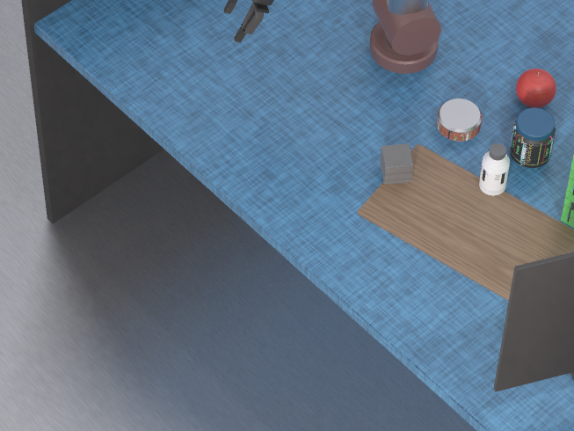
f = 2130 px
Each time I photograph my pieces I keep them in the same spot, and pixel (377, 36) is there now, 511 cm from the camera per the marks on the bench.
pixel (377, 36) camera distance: 511 cm
